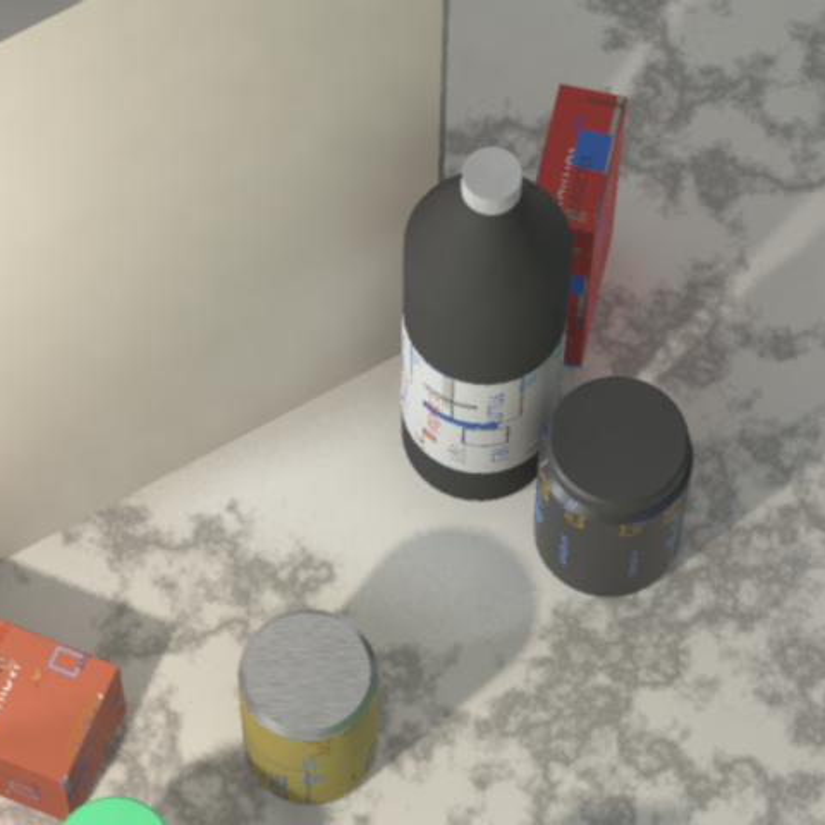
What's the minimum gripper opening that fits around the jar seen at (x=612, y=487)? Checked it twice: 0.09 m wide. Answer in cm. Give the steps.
Real size = 9.0 cm (as stated)
So the width is 9.0 cm.
